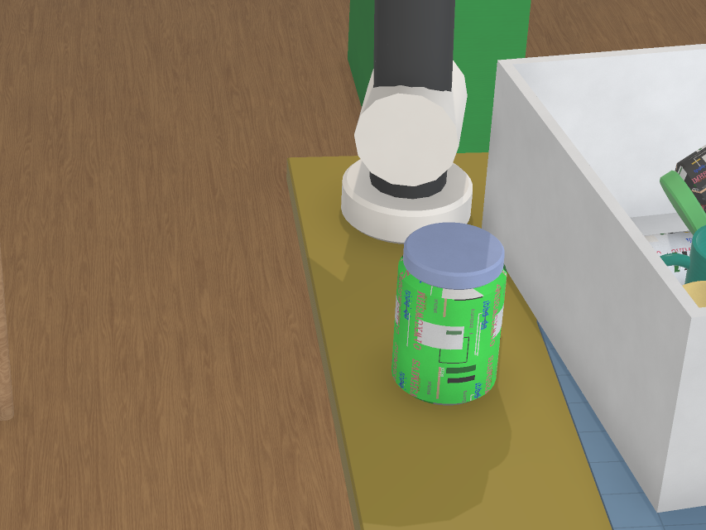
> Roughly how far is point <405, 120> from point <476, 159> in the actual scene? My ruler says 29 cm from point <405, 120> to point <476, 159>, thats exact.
A straight line from point <405, 120> to point <476, 159> would be 29 cm long.
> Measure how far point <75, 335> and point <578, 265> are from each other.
The distance from point <75, 335> to point <578, 265> is 205 cm.
